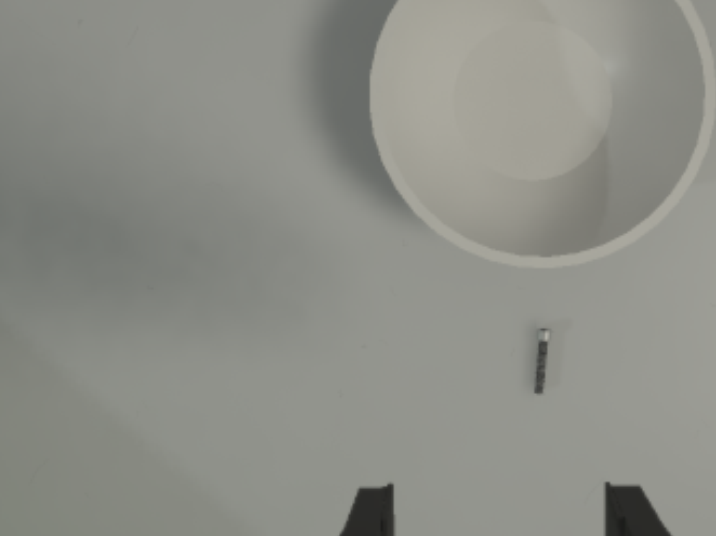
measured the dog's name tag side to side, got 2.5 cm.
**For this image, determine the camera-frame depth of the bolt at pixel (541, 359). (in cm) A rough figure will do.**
28

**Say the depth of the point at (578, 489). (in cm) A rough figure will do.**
28

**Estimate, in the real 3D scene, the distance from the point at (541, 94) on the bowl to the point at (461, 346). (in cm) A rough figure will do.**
8

